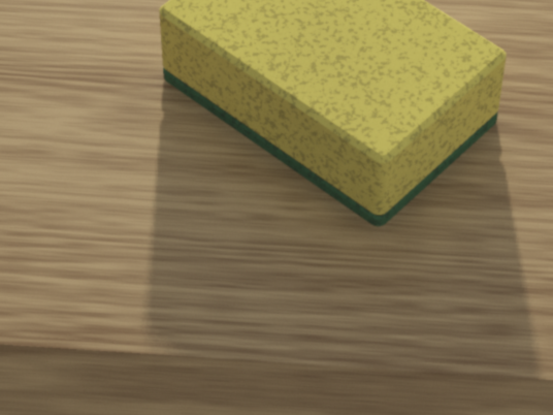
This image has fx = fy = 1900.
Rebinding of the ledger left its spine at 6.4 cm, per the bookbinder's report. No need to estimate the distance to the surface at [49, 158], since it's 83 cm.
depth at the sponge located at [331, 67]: 80.2 cm.
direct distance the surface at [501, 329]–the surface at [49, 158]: 21.2 cm.
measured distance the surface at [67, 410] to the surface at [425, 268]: 16.3 cm.
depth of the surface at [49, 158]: 83 cm.
